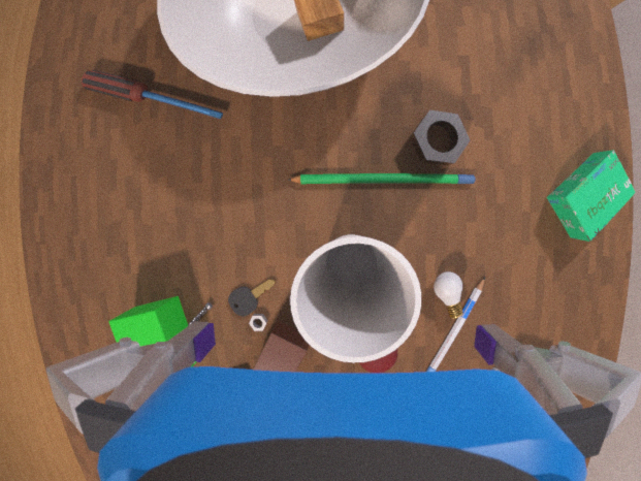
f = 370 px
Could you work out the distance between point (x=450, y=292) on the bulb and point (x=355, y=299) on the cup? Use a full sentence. Taking depth into account, point (x=450, y=292) on the bulb and point (x=355, y=299) on the cup are 7.4 cm apart.
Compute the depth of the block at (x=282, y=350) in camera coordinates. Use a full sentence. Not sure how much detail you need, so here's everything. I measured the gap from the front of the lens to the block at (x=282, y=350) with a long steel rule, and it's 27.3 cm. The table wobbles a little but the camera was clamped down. The block at (x=282, y=350) sits 27.3 cm from the camera.
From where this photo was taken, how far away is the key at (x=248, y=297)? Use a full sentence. The key at (x=248, y=297) has a depth from the camera of 29.8 cm.
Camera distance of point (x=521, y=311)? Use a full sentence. Relative to the camera, point (x=521, y=311) sits at a depth of 28.8 cm.
